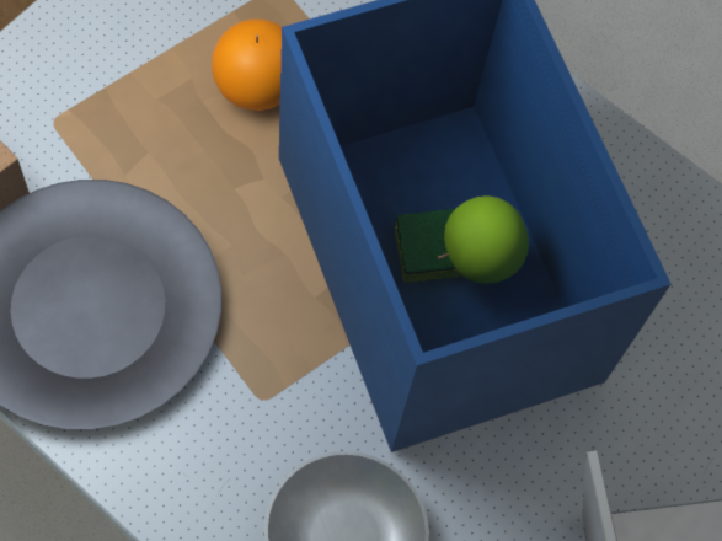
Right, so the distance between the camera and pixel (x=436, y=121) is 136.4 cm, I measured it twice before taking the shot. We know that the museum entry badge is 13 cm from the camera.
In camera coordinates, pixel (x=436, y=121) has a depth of 136.4 cm.
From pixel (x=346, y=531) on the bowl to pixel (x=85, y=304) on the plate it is 30.6 cm.
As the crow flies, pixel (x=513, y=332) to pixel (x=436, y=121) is 36.9 cm.
